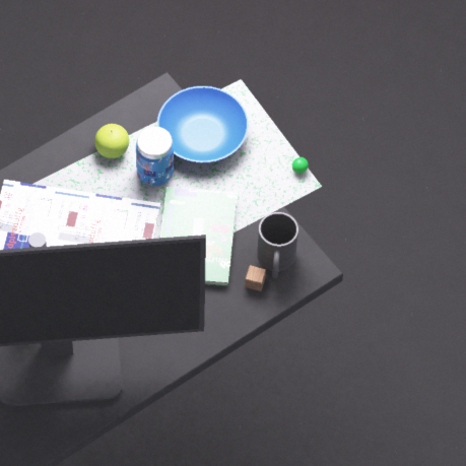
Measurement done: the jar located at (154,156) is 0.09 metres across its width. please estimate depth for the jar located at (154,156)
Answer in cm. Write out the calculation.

True size = 9.0 cm (from the question)
Edges: (136, 156), (173, 156)
Apparent size = 173 - 136 = 37 px
Focal length ≈ 1990 px
Depth = focal length · true size / apparent size = 1990 · 9.0 / 37 = 484.1 cm
